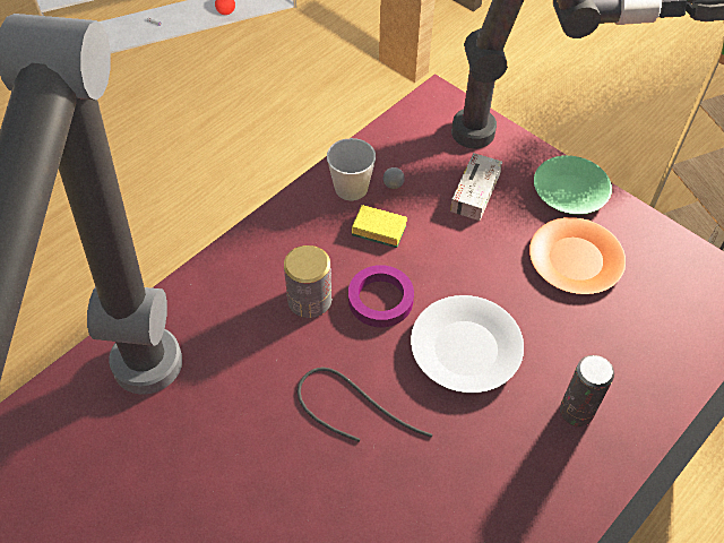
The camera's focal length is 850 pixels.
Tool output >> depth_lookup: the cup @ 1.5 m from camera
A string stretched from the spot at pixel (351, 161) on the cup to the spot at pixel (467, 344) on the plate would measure 0.4 m.
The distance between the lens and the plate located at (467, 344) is 1.3 m.
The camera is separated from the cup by 1.5 m.
